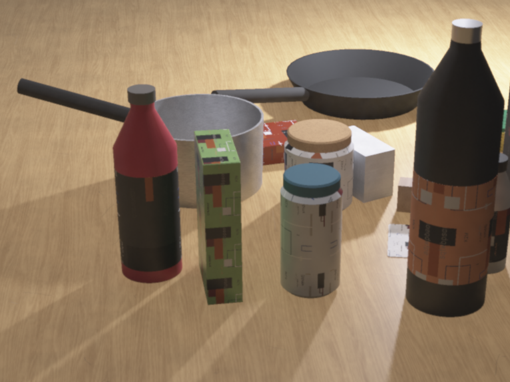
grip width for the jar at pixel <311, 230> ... 0.065 meters
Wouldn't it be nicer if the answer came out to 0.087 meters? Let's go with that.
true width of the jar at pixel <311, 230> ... 0.065 meters
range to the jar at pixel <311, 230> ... 1.164 meters
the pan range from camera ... 1.835 meters
